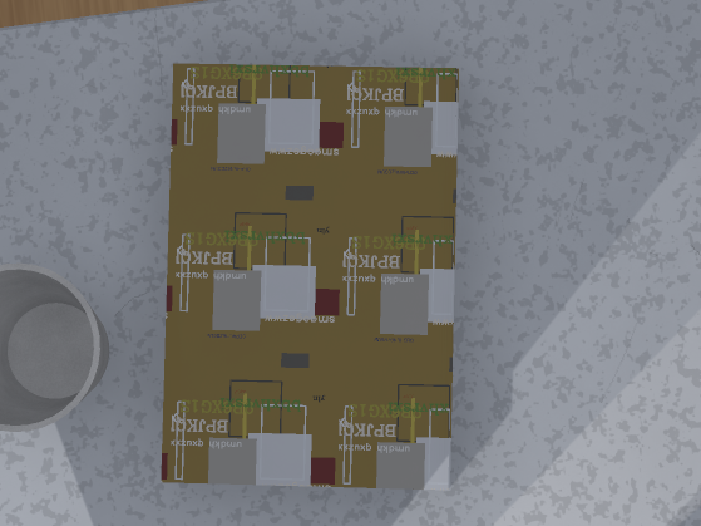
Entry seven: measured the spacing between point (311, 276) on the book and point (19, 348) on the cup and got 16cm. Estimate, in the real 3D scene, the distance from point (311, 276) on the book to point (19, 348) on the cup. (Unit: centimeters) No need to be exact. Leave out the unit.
16
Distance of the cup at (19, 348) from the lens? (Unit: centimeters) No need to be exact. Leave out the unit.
111
